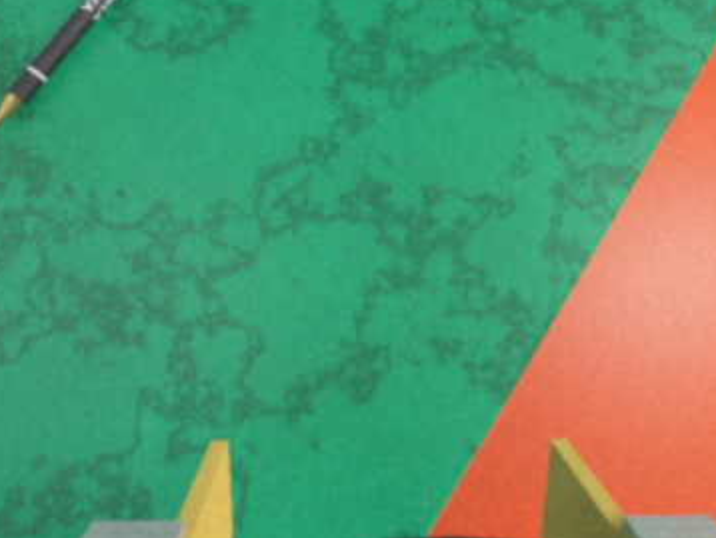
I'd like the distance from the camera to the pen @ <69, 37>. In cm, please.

Roughly 22.5 centimeters.

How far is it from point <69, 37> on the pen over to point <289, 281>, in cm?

Around 14.2 centimeters.

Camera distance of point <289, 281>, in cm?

Its depth is about 21.2 centimeters.

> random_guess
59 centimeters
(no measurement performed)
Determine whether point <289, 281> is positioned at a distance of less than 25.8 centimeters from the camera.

yes

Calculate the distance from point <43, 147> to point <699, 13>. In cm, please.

Straight line: 28.9 centimeters.

